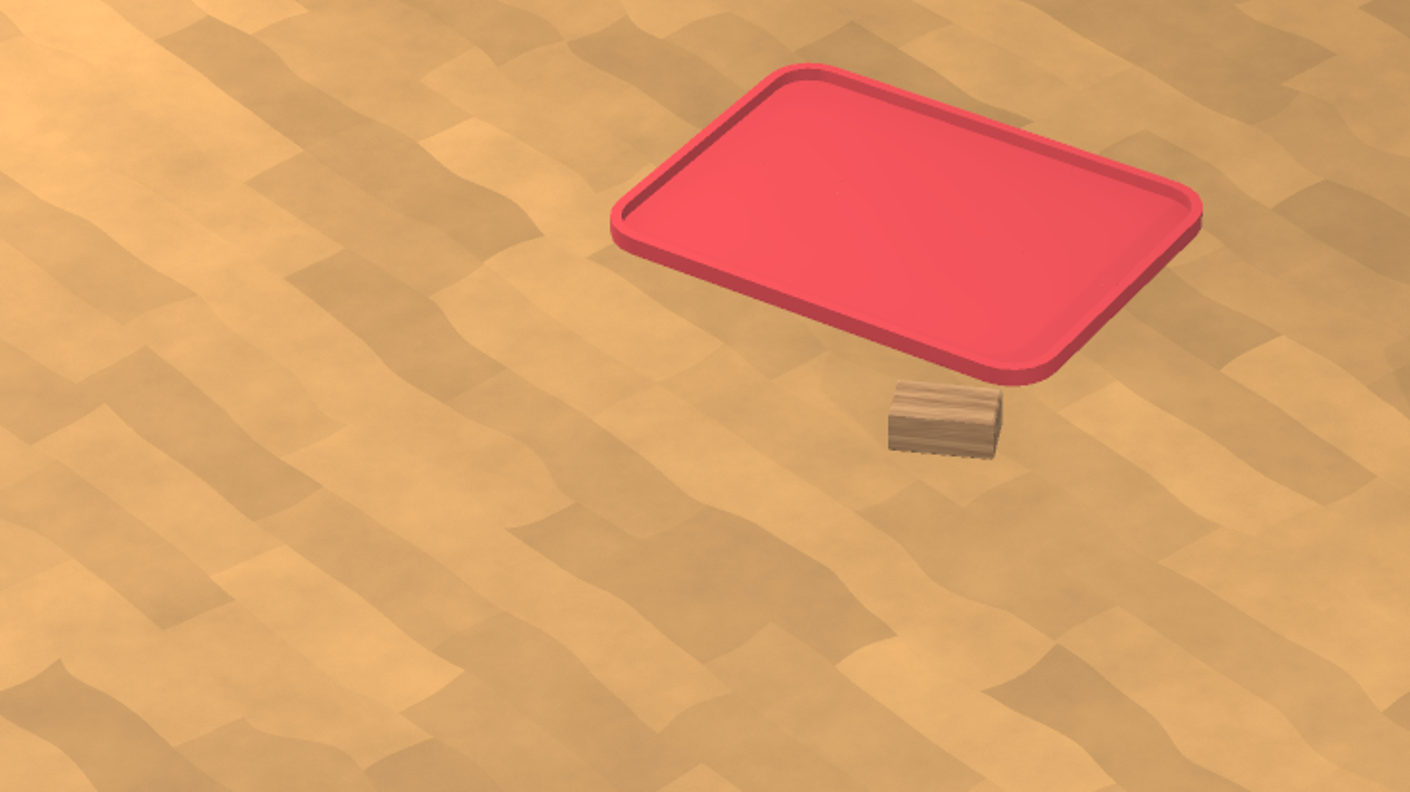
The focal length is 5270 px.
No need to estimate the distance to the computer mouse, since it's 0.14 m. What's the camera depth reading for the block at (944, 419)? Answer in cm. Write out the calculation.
Real size ≈ 3.8 cm
Endpoints: (941, 453), (948, 384)
Size in pixels = √((948 - 941)² + (453 - 384)²) = 69 px
Depth = focal length × real size / size in pixels = 5270 × 3.8 / 69 = 290.2 cm
